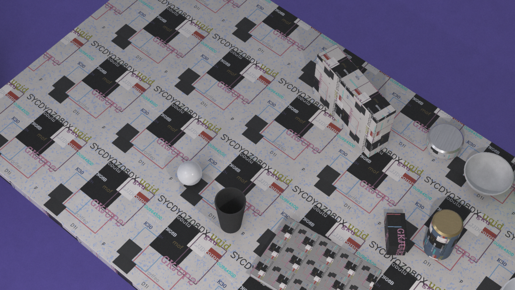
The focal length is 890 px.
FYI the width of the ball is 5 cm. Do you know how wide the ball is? 5 cm.
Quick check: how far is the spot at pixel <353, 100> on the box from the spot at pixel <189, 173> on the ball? 37 cm.
